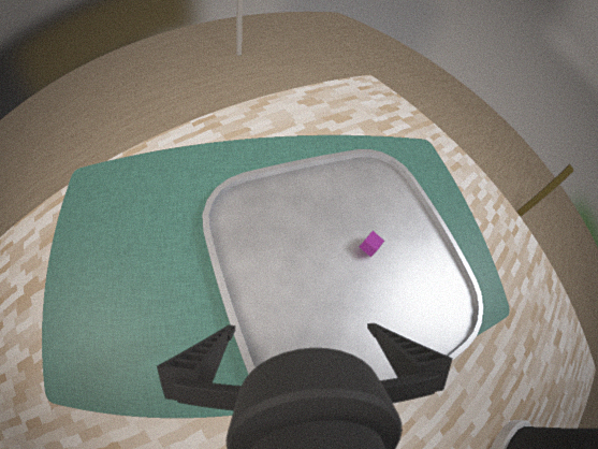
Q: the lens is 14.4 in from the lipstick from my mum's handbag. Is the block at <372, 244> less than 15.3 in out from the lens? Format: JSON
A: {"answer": true}
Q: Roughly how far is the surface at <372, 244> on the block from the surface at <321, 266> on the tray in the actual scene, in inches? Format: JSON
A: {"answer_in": 2.4}
